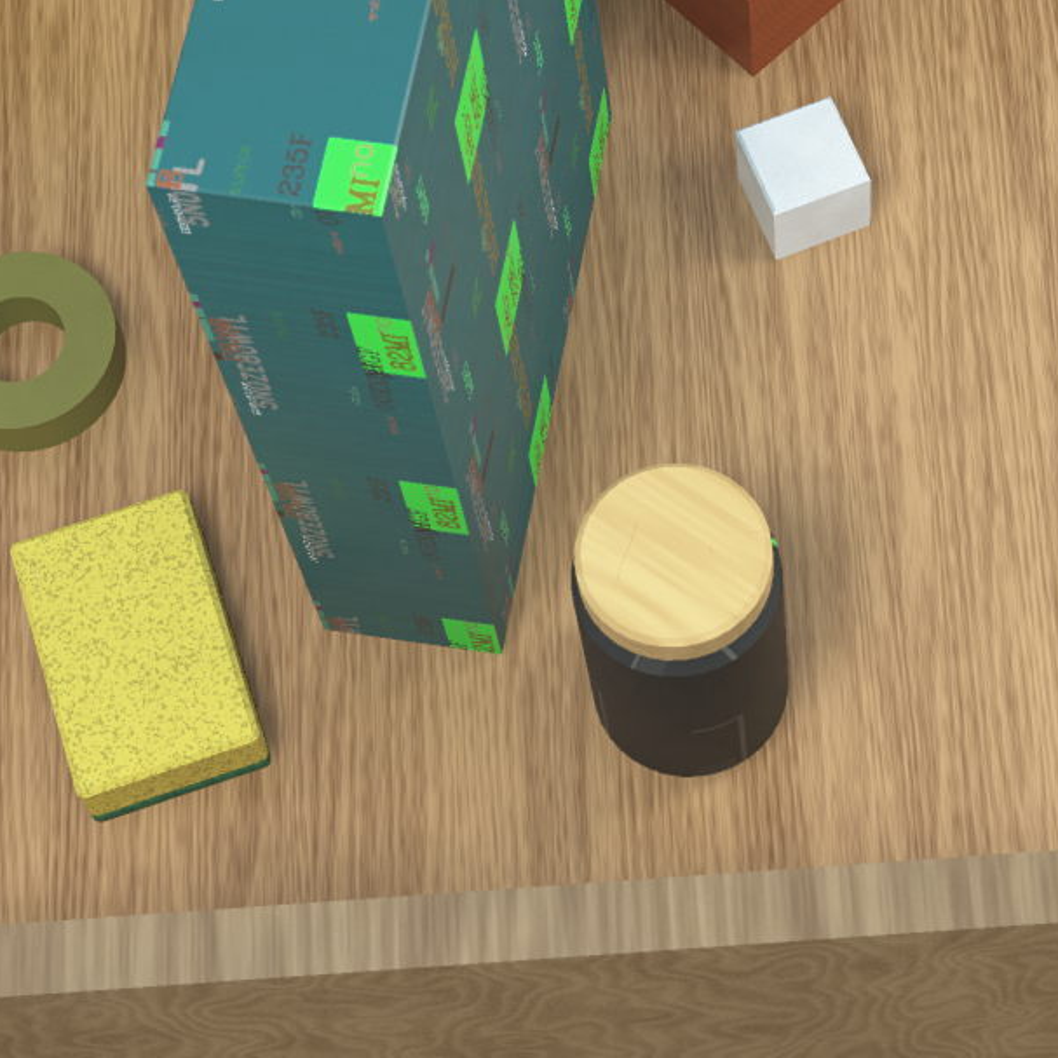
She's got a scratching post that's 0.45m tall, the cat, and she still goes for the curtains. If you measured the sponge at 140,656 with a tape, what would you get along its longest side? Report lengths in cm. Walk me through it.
Depth ≈ 109.4 cm
Edge pixels: (95, 516), (180, 795)
Span in pixels = √((180 − 95)² + (795 − 516)²) = 292 px
Focal length ≈ 3400 px
Real span = depth × span in pixels / focal length = 109.4 × 292 / 3400 = 9.4 cm
